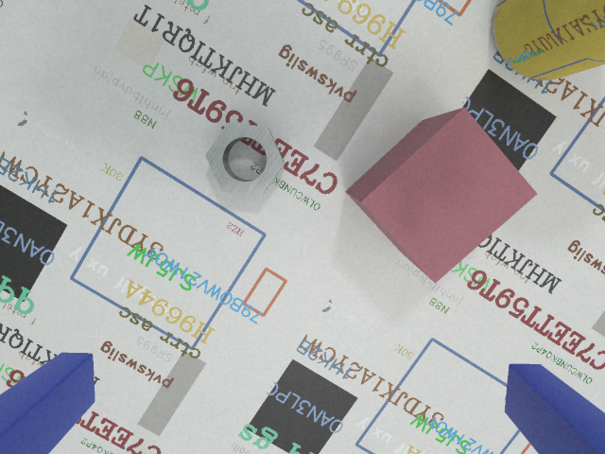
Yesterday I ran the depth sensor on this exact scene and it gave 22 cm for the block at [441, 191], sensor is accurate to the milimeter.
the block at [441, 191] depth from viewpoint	22 cm
